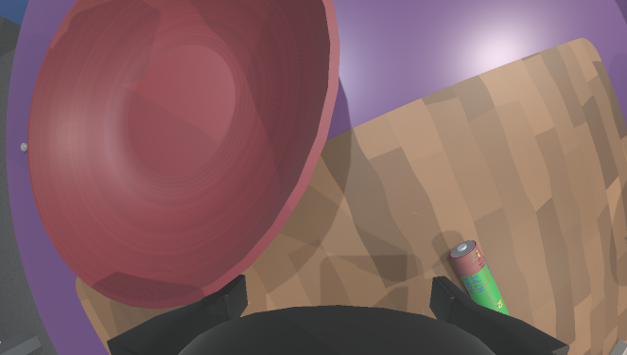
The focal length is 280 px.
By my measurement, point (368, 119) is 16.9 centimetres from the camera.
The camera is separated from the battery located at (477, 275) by 14.2 centimetres.
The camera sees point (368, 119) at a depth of 16.9 centimetres.
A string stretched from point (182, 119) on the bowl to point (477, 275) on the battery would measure 22.1 centimetres.
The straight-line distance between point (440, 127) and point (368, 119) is 4.8 centimetres.
